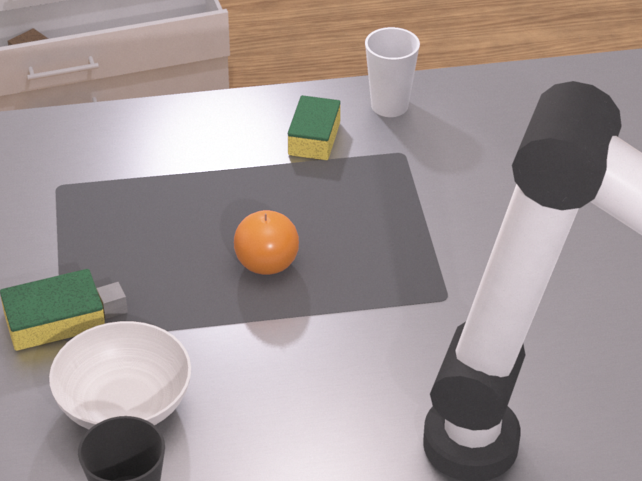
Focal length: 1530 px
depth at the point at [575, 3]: 11.5 feet.
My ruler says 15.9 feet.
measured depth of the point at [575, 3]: 15.9 feet.
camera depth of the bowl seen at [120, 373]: 8 feet.
